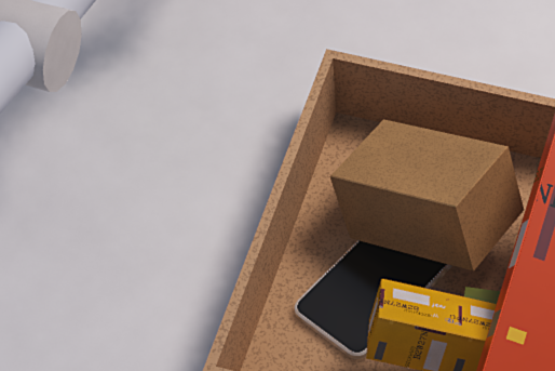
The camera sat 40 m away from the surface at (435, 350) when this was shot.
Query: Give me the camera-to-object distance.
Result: That 40 m doesn't fit this picture. I'd estimate 1.28 m.
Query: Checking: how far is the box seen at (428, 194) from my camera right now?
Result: 1.31 m
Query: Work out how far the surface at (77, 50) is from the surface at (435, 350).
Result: 0.35 m
